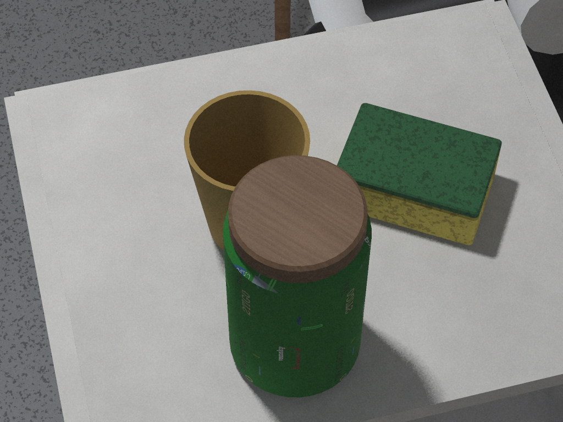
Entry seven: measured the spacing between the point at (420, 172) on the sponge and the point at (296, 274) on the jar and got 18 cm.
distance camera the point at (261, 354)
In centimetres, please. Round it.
74
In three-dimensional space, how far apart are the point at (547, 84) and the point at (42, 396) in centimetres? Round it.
119
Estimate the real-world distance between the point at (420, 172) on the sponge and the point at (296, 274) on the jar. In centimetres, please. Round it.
18
